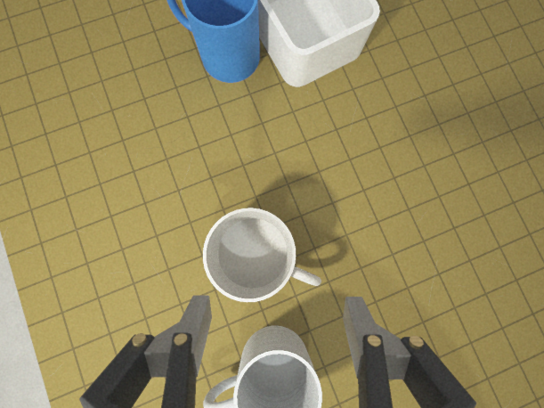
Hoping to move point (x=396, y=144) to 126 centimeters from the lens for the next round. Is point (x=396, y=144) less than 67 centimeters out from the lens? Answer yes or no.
Yes.
